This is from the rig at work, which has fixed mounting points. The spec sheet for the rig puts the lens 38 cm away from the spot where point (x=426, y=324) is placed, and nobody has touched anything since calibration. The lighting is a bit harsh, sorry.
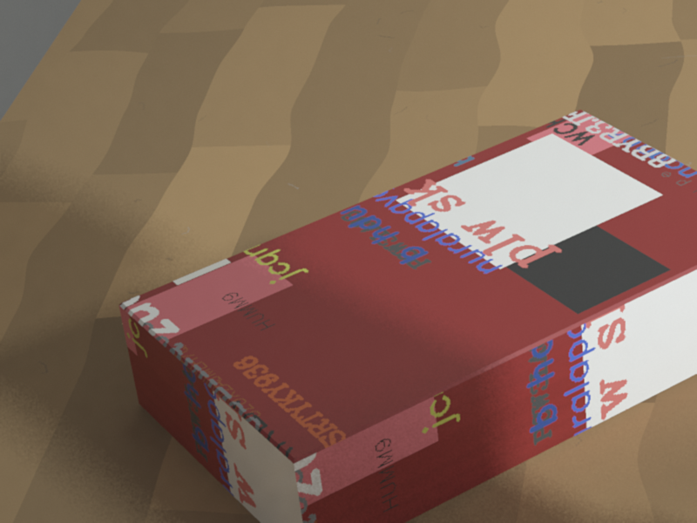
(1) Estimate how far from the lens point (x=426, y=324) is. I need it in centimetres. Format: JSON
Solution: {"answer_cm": 38}
